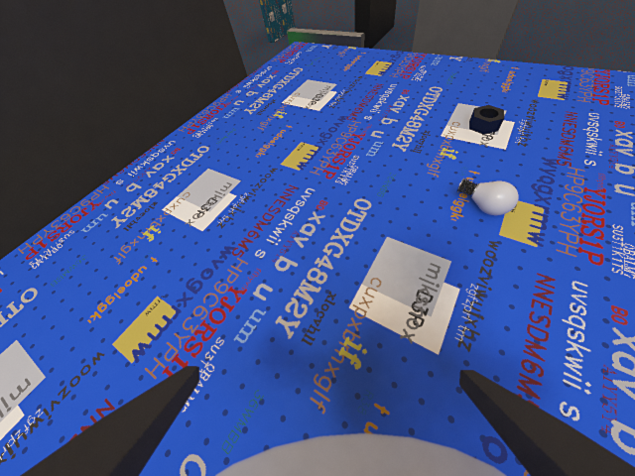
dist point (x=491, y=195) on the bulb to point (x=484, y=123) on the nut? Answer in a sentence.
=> It comes to 10.6 cm.
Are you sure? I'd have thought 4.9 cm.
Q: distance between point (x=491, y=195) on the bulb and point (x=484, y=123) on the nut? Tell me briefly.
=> Approximately 10.6 cm.
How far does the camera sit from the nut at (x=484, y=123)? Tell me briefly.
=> Around 24.2 cm.
